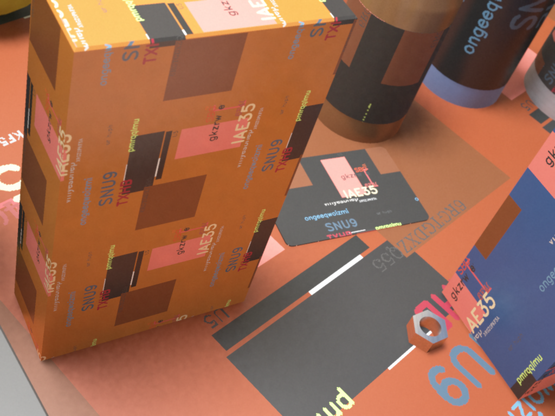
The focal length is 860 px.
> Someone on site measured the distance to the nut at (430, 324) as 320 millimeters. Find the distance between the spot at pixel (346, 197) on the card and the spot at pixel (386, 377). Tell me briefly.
84 millimeters
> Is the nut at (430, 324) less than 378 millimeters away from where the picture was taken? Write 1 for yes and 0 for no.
1
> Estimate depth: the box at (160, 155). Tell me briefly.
Depth: 221 millimeters.
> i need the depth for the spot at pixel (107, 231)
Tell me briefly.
235 millimeters.
